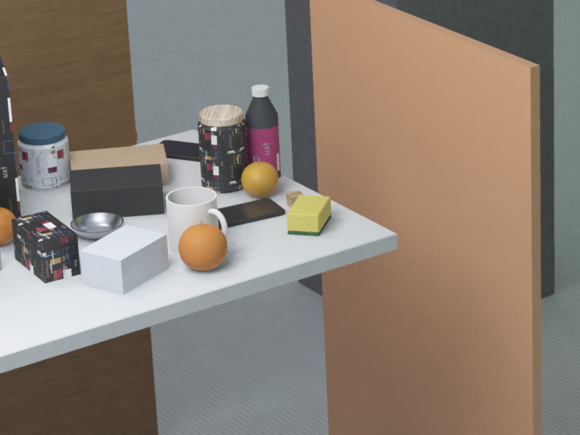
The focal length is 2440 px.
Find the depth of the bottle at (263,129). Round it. 14 ft
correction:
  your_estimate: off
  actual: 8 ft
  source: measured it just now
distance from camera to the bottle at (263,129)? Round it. 8 ft
